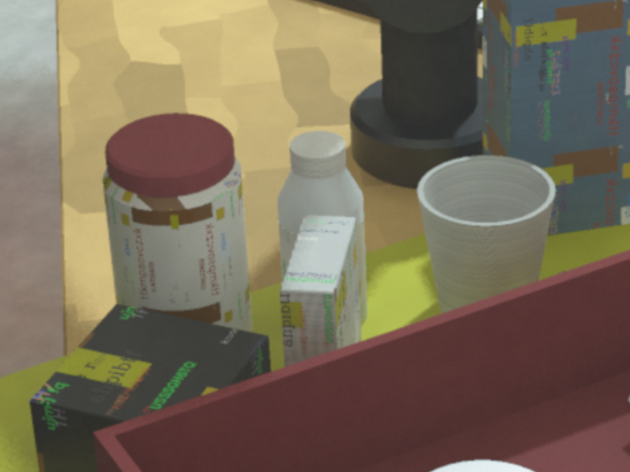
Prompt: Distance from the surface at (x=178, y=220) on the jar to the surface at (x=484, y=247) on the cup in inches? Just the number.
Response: 6.5

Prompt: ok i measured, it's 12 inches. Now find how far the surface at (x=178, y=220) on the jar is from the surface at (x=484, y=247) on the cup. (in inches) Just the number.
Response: 12

